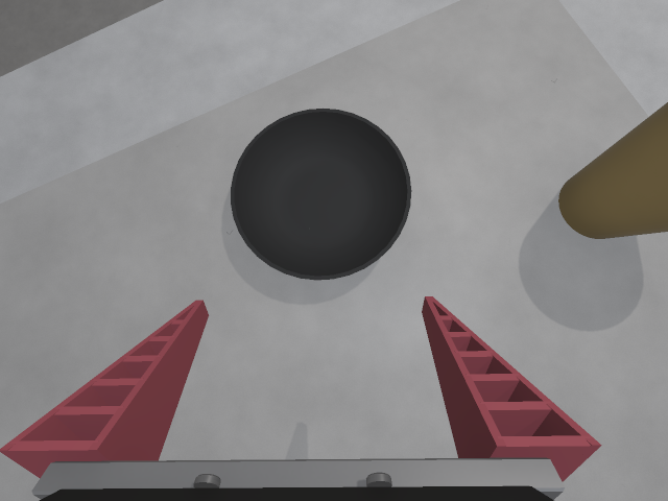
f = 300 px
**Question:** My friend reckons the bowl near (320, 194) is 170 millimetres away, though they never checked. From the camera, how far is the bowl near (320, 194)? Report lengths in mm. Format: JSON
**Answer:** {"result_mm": 252}

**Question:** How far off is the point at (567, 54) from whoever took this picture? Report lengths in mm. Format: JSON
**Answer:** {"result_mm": 273}

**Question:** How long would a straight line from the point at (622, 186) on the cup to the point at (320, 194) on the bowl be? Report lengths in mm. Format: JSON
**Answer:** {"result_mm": 201}

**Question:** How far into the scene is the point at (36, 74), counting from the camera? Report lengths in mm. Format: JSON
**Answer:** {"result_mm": 289}

